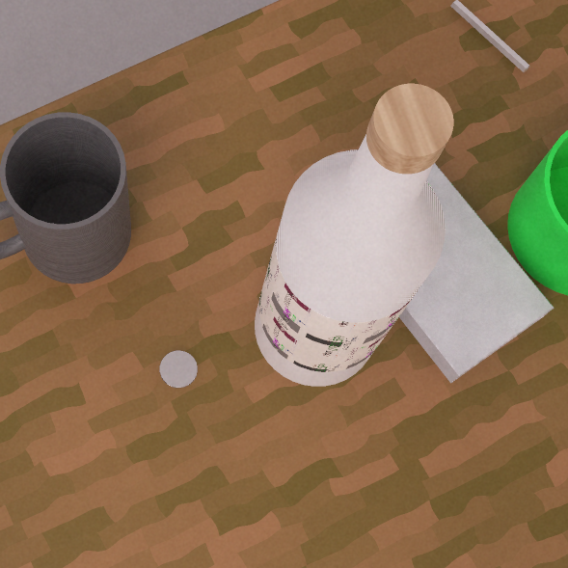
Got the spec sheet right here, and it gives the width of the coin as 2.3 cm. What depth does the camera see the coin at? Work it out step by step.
Real size = 2.3 cm (given)
Edge pixels: (165, 356), (192, 382)
Size in the image = sqrt((192 - 165)^2 + (382 - 356)^2) = 37 px
Focal length: about 1170 px
Depth = focal length * real size / size in the image = 1170 * 2.3 / 37 = 72.7 cm
